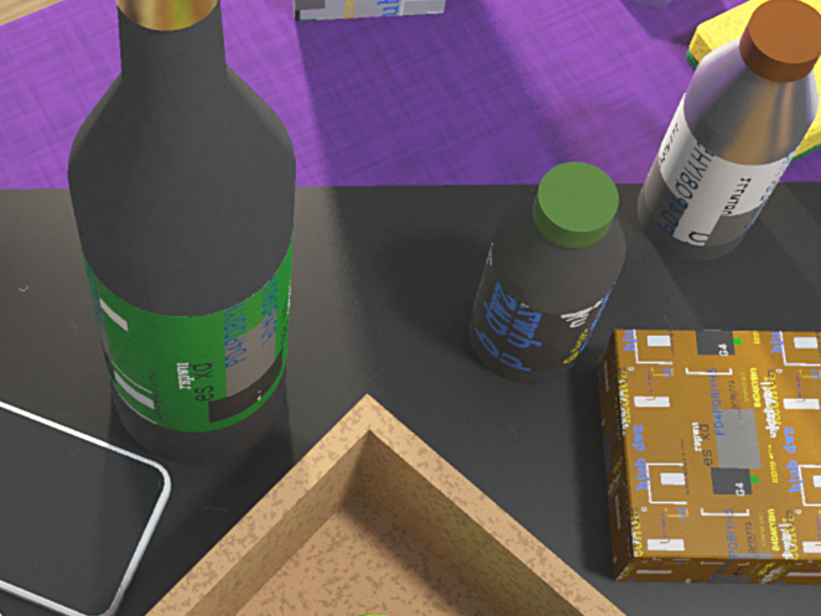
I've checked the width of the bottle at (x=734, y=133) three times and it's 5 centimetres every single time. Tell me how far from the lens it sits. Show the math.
Real size ~ 5.0 cm (from the question)
Opposite edges: (684, 97), (790, 158)
Size in the image = sqrt((790 - 684)**2 + (158 - 97)**2) = 122 px
Focal length ~ 1570 px
Depth = focal length * real size / size in the image = 1570 * 5.0 / 122 = 64.3 cm
